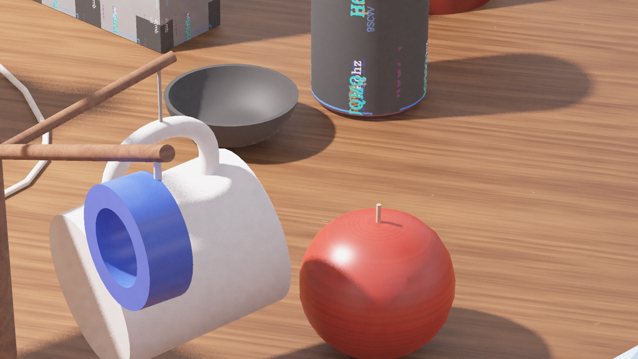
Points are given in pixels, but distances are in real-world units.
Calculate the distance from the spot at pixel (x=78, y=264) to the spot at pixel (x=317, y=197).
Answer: About 261 millimetres
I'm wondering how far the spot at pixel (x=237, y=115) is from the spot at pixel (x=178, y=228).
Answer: About 546 millimetres
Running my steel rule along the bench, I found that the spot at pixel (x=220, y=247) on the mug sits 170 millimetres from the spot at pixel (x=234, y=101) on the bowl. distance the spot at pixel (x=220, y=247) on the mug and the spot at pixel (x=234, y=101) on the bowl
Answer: 170 millimetres
